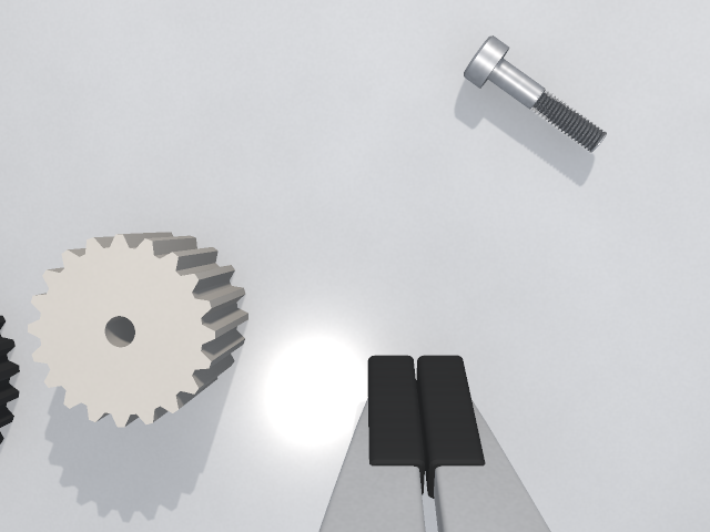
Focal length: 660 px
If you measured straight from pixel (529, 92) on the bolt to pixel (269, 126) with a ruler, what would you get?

That's roughly 5.4 centimetres.

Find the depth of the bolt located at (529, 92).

12.8 centimetres.

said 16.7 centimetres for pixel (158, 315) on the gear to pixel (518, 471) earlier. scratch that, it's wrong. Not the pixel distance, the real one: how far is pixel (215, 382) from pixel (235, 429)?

Somewhere around 1.1 centimetres.

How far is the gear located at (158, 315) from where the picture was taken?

12.1 centimetres.

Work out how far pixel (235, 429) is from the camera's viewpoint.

I'd estimate 14.6 centimetres.

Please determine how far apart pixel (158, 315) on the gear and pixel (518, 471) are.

My estimate is 8.1 centimetres.

